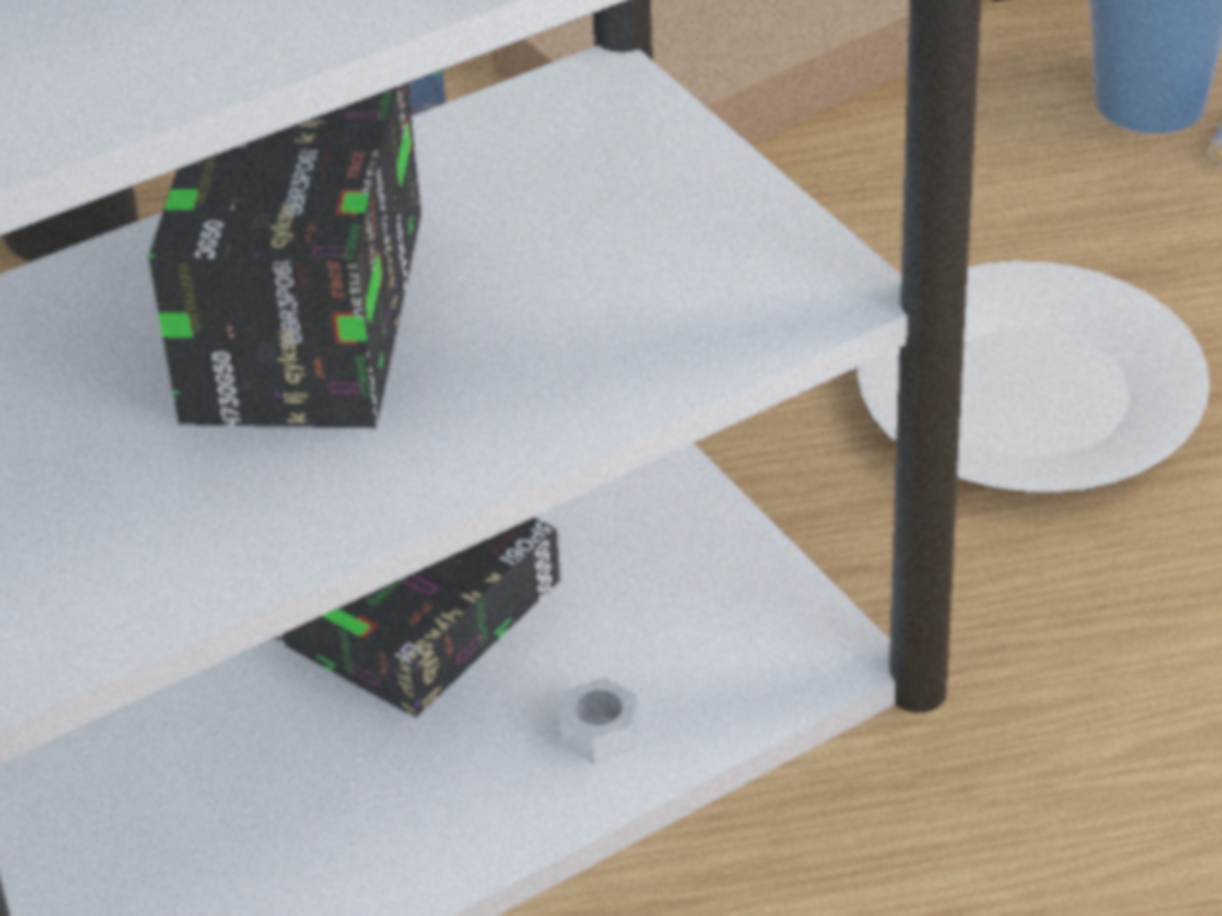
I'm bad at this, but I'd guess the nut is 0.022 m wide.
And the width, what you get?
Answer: 0.027 m
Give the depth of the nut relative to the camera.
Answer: 1.014 m
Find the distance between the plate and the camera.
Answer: 1.173 m
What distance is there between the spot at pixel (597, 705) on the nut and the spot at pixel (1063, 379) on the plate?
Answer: 0.265 m
